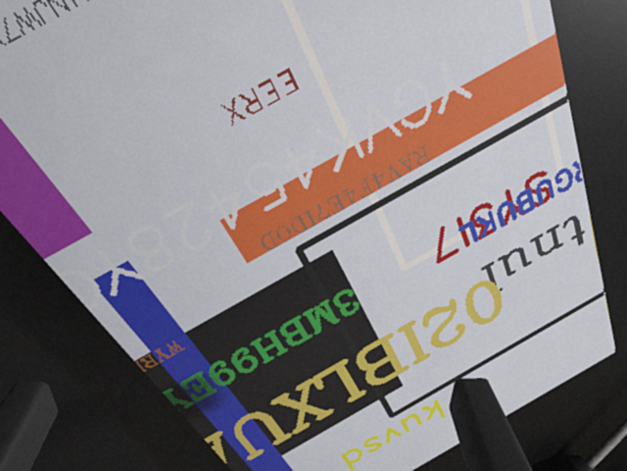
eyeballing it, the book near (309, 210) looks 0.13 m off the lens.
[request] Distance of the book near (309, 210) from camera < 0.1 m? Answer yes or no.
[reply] no
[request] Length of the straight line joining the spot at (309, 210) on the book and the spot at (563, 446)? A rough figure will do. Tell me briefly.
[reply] I'd say 0.17 m.
